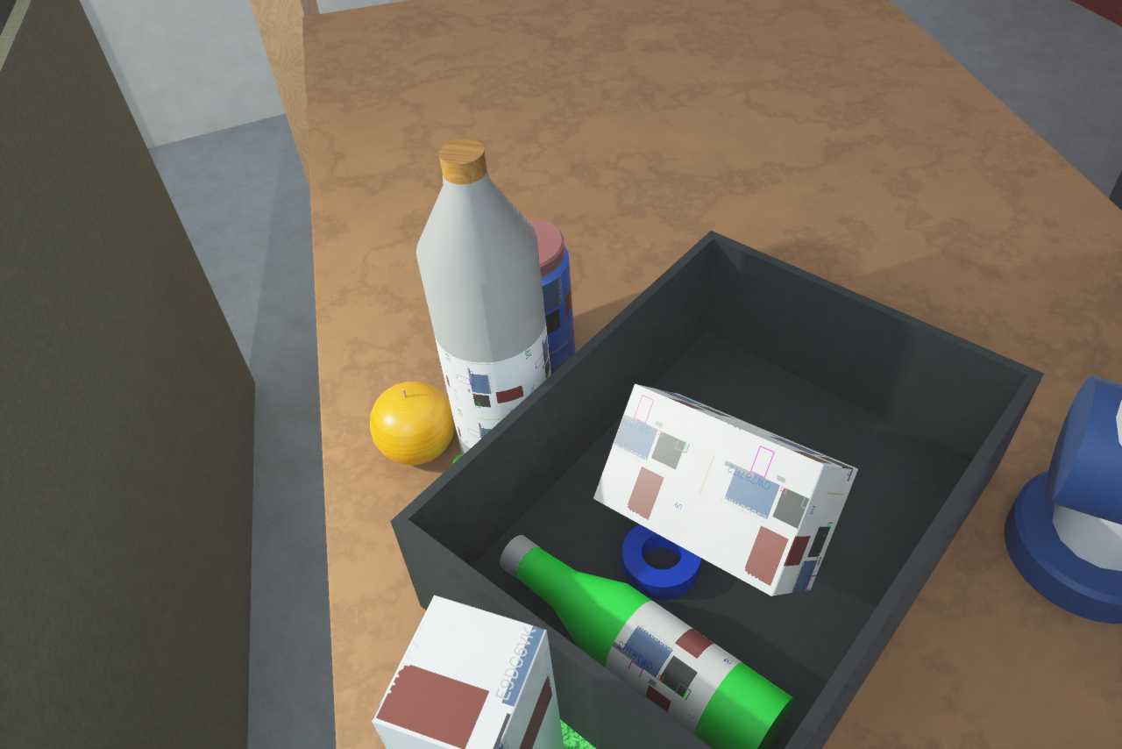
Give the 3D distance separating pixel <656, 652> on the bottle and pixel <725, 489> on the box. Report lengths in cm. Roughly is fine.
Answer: 12
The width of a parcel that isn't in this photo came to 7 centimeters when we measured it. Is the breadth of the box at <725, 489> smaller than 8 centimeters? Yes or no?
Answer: No
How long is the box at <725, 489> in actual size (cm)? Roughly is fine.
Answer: 17
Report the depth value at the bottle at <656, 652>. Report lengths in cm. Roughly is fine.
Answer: 61
